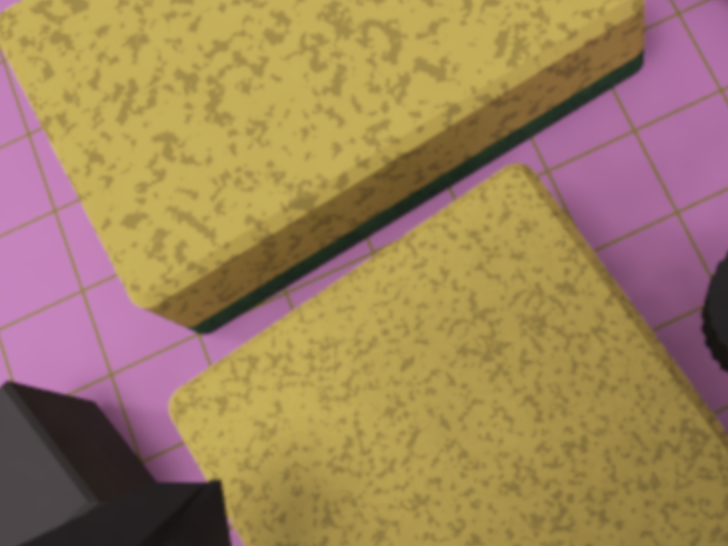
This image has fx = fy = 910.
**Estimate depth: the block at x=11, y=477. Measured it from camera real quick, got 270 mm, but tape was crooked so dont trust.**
163 mm

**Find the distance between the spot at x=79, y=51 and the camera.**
186 mm

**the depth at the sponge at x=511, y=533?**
133 mm

